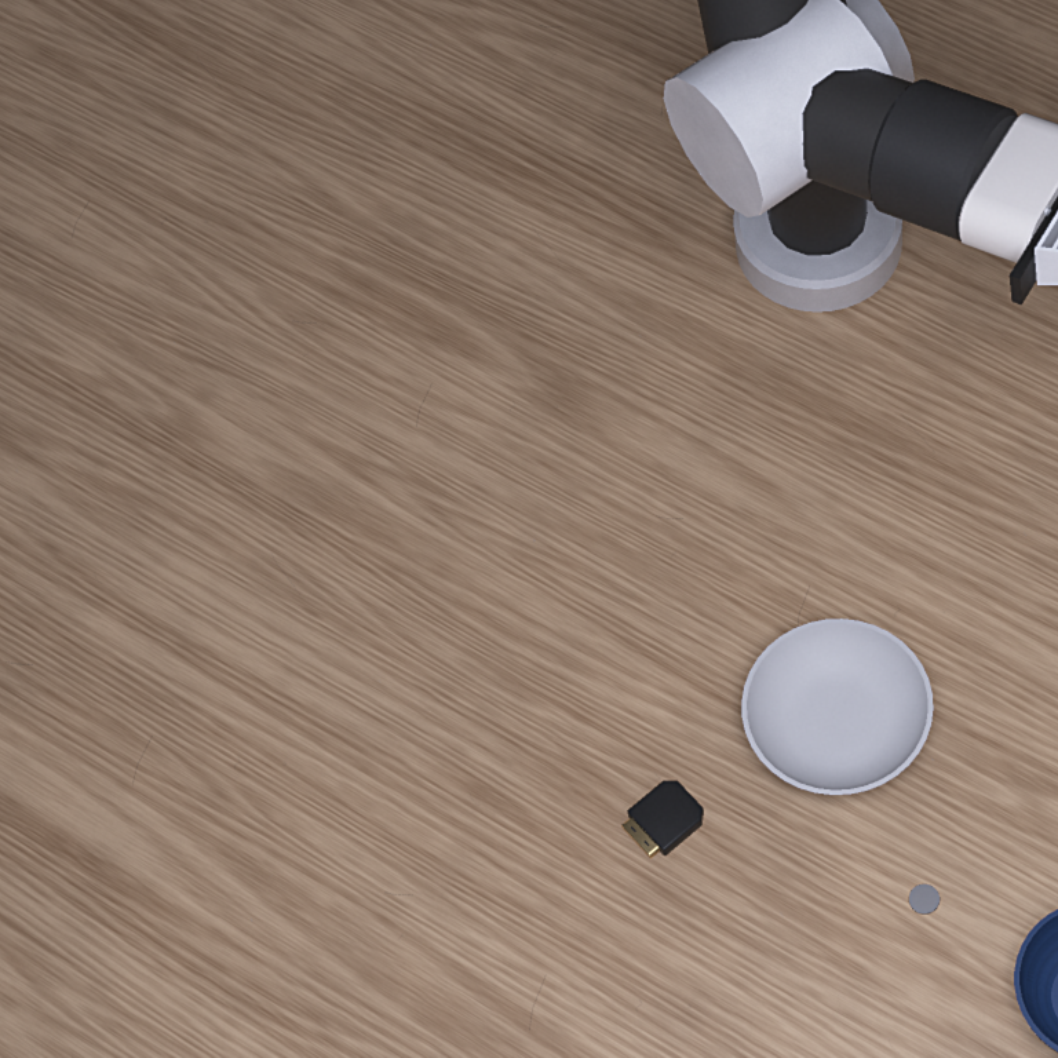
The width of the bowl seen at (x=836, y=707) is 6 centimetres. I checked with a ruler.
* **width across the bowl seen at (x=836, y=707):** 6 centimetres
